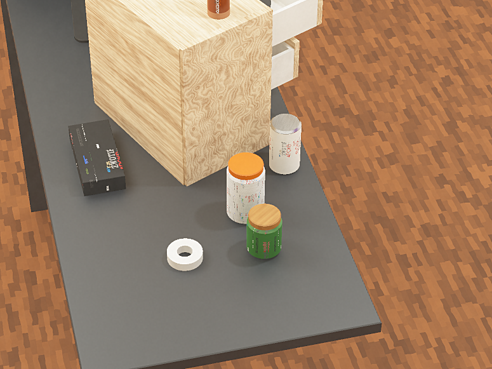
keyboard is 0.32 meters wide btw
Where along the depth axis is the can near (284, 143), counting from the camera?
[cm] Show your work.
Actual span ≈ 6.4 cm
Opposite edges: (269, 143), (299, 144)
Span in the image = sqrt((299 - 269)^2 + (144 - 143)^2) = 30 px
Focal length ≈ 1300 px
Depth = focal length * actual span / span in the image = 1300 * 6.4 / 30 = 277.3 cm
